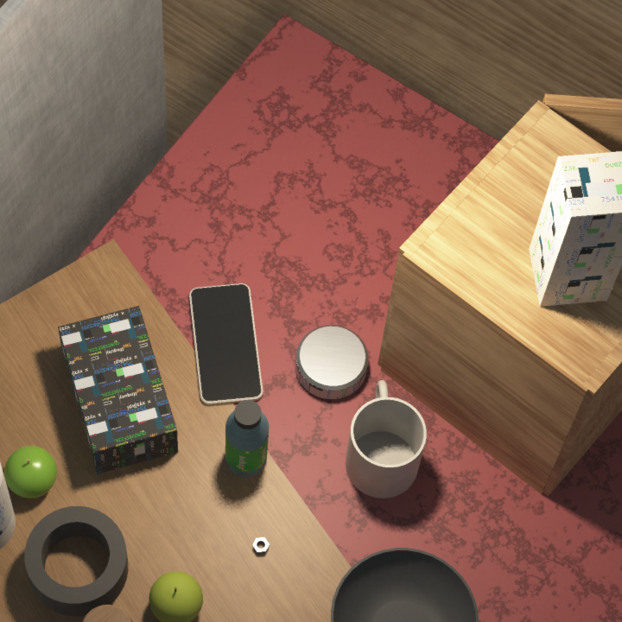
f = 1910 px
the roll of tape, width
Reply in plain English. Looks like 0.11 m.
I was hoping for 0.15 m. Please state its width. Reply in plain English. I'd put it at 0.11 m.
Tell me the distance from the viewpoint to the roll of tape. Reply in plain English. About 2.15 m from the camera.
